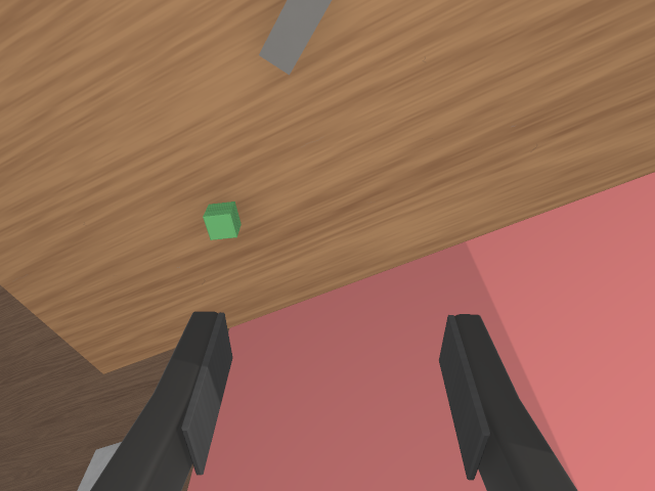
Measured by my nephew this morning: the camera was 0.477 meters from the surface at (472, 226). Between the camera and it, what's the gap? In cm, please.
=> 47.7 cm
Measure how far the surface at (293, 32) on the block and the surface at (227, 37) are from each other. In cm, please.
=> about 6 cm
